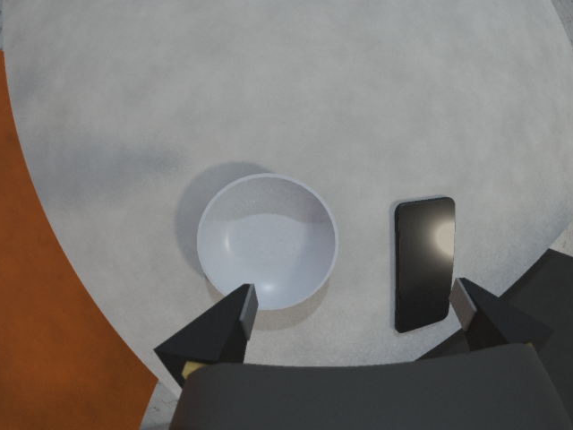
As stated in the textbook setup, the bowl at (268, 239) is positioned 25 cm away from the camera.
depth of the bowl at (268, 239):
25 cm
